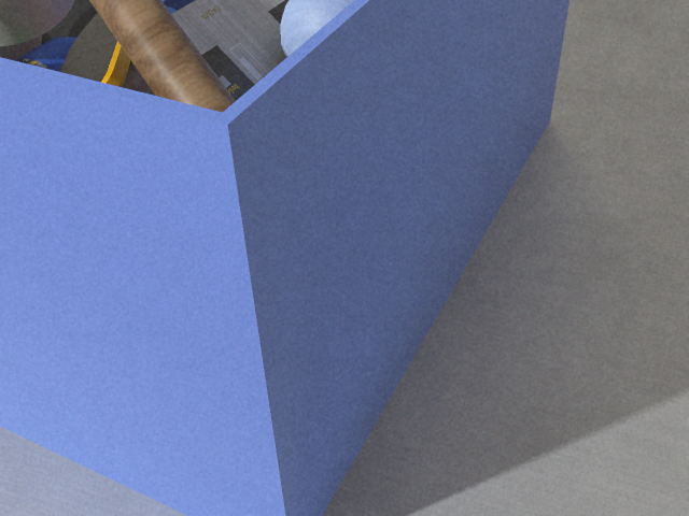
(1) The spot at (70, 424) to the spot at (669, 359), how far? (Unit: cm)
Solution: Around 30.5 centimetres.
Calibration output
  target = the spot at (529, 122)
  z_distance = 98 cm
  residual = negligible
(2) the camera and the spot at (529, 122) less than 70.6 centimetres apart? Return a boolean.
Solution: false
